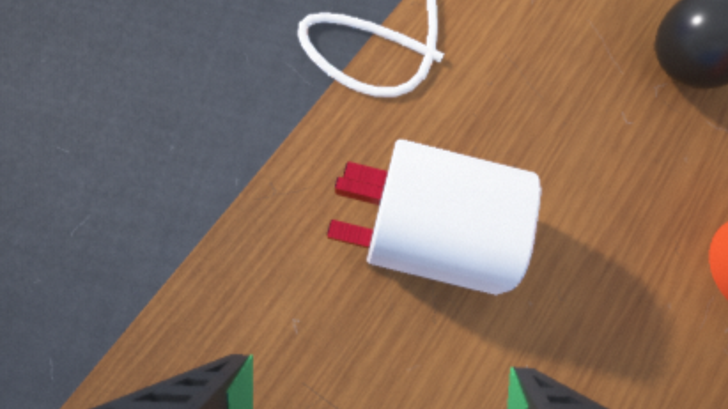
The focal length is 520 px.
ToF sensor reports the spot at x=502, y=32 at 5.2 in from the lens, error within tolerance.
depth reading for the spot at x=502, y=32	5.2 in
